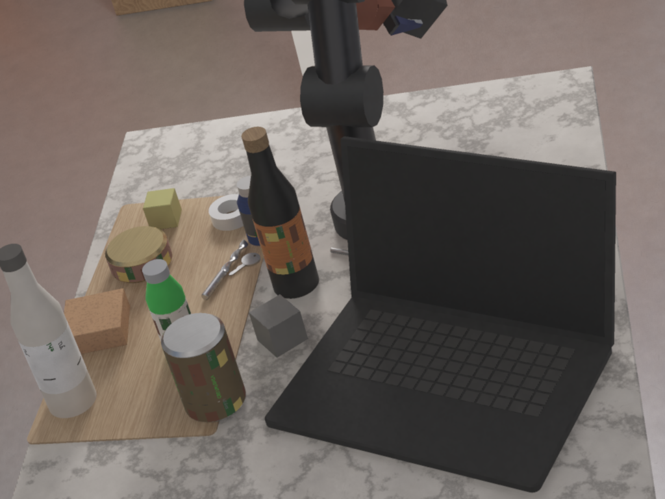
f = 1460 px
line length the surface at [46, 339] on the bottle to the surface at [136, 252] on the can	0.3m
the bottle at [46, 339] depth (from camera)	1.7m
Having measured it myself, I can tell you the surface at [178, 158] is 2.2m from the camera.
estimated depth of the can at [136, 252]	2m
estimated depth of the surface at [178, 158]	2.2m
